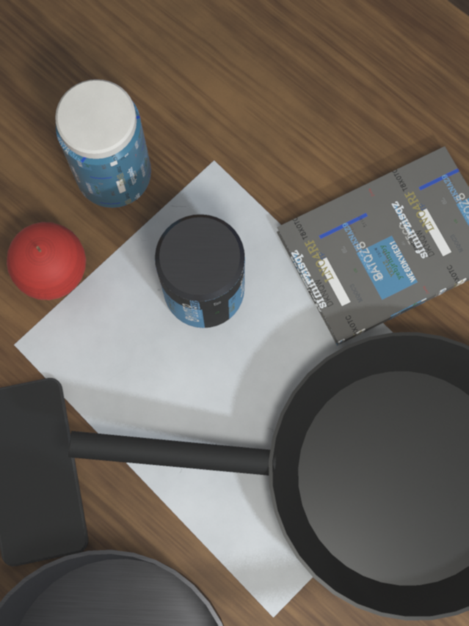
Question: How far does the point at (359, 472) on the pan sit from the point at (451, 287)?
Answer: approx. 18.8 cm

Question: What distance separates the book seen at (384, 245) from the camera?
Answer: approx. 97.6 cm

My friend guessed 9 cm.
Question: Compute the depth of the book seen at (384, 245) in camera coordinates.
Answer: approx. 97.6 cm

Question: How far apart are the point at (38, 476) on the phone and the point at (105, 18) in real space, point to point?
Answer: approx. 44.5 cm

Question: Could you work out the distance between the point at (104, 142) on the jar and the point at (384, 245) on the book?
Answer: approx. 27.5 cm

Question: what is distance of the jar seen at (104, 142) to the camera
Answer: approx. 87.2 cm

